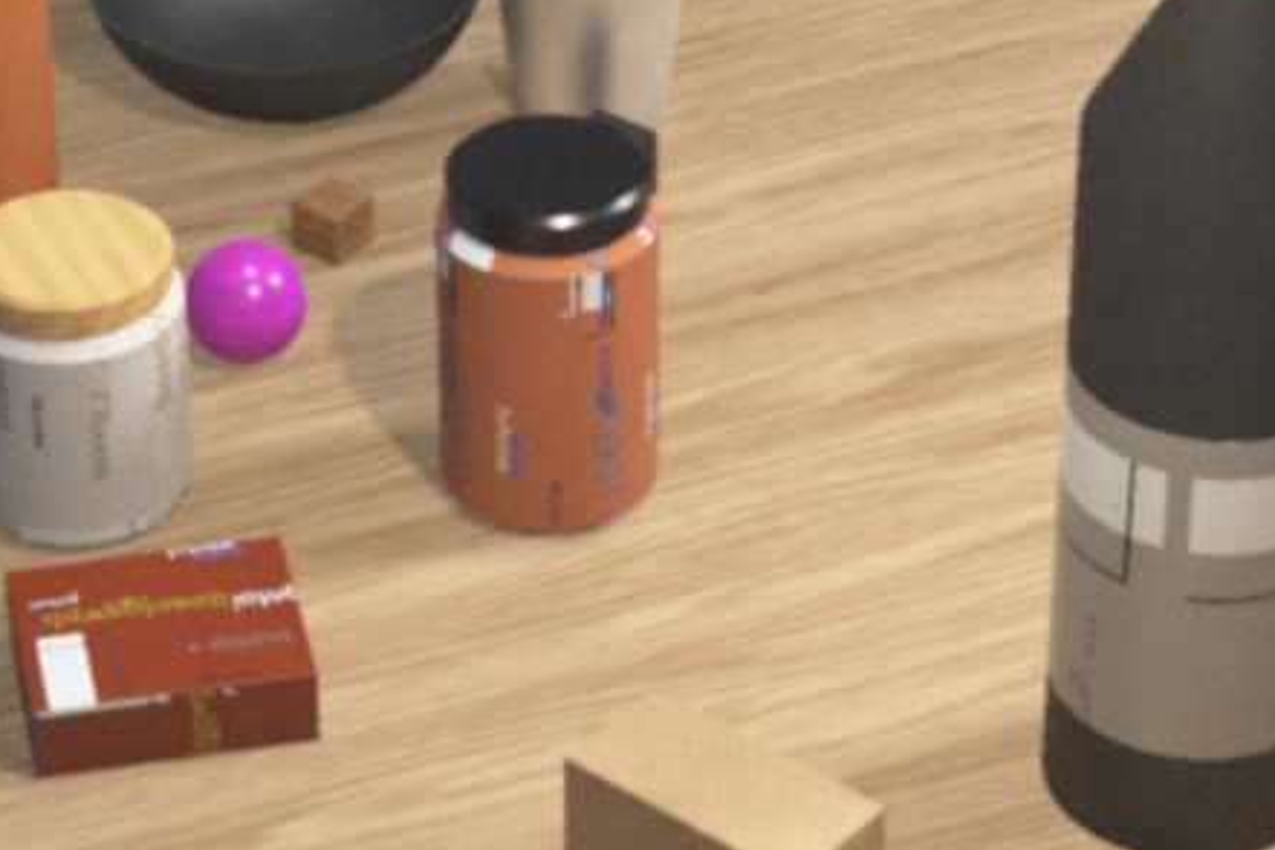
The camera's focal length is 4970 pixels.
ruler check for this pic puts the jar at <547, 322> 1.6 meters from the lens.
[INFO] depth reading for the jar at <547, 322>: 1.6 meters
